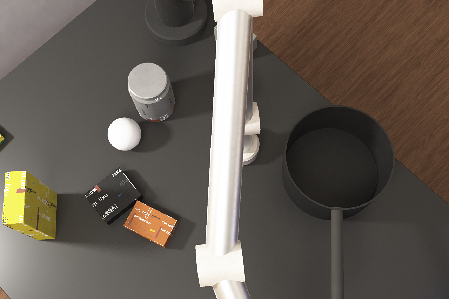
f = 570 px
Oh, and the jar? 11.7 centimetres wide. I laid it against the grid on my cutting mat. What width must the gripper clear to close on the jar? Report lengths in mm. 117 millimeters.
